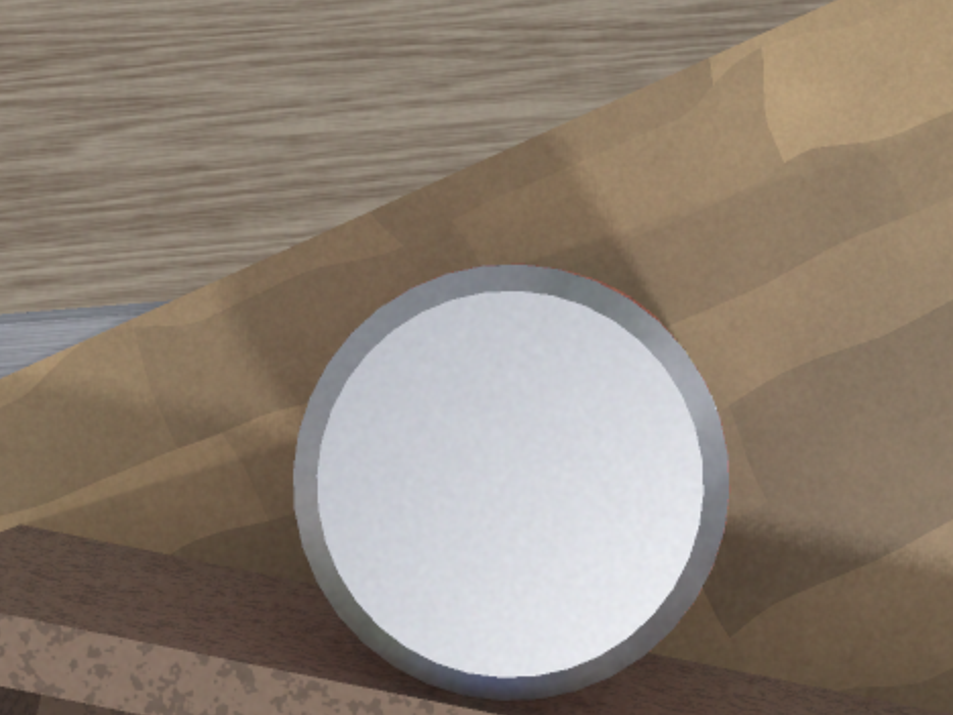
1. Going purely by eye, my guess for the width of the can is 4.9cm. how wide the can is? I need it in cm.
6.5
